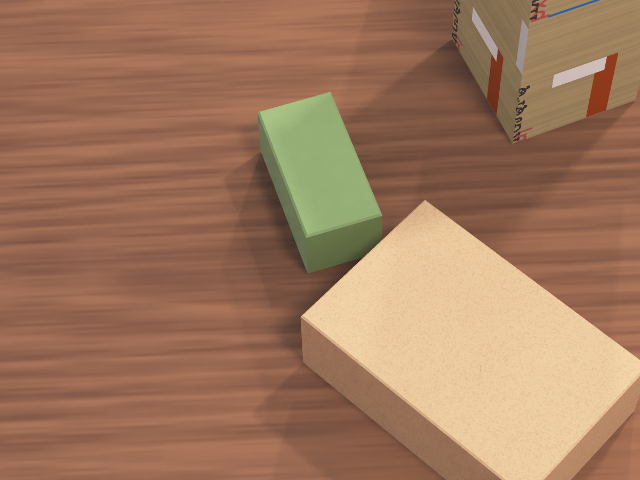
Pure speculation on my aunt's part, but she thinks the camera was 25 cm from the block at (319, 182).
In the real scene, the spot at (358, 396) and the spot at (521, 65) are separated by 17 cm, point to point.
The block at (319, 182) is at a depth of 75 cm.
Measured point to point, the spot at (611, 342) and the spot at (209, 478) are 18 cm apart.
